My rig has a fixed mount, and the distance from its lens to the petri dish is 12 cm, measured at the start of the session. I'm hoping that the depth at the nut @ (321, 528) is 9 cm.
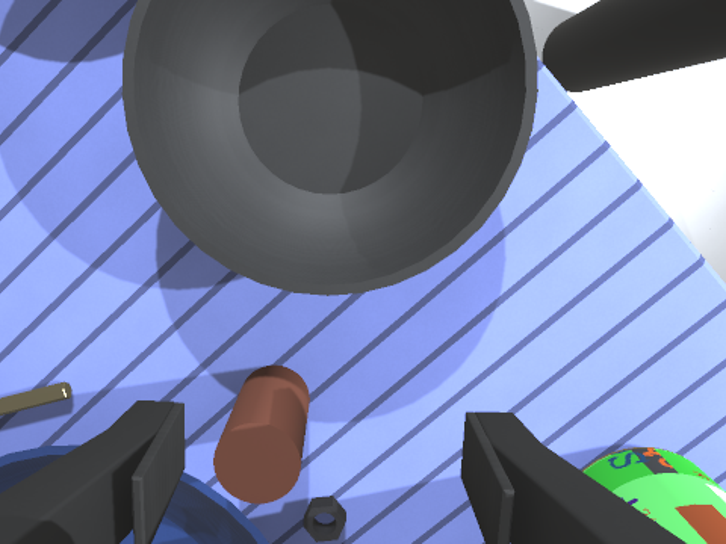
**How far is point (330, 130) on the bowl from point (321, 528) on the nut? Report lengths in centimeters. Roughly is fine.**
About 13 cm.

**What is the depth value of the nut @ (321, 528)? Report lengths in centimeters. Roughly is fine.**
About 22 cm.

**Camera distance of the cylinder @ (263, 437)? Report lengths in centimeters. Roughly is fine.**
About 17 cm.

